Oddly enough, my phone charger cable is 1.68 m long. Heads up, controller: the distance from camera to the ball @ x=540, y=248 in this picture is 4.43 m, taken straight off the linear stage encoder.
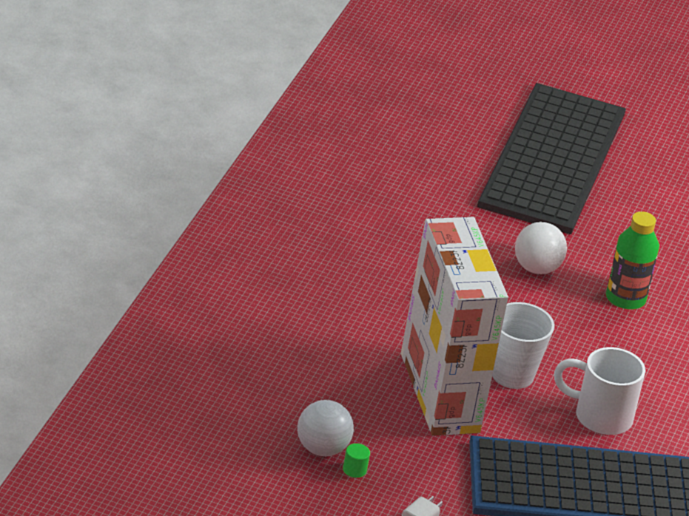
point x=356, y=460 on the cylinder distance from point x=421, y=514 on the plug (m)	0.11
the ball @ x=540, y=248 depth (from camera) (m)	4.43
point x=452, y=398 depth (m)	4.16
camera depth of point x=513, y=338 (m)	4.23
